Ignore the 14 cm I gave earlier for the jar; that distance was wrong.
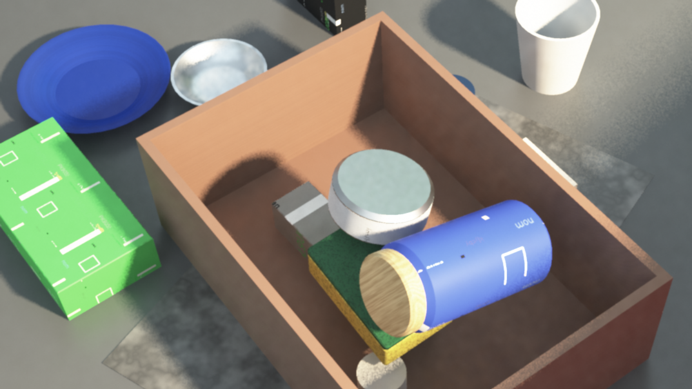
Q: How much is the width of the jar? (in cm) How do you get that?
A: Depth ≈ 89.4 cm
Opposite edges: (439, 224), (472, 311)
Size in pixels = sqrt((472 - 439)^2 + (311 - 224)^2) = 93 px
Focal length ≈ 1170 px
Actual size = depth * size in pixels / focal length = 89.4 * 93 / 1170 = 7.1 cm
